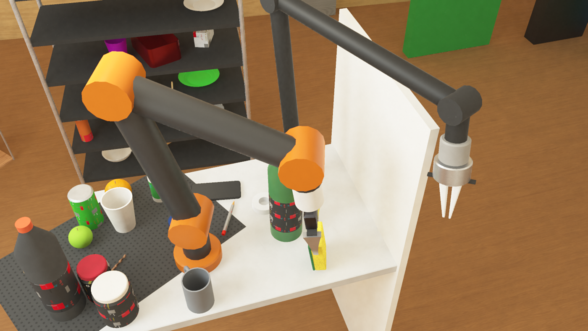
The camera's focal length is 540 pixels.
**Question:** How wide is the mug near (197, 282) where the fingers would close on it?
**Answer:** ~6.4 cm.

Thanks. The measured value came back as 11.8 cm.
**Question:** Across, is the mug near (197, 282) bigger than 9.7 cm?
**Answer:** Yes.

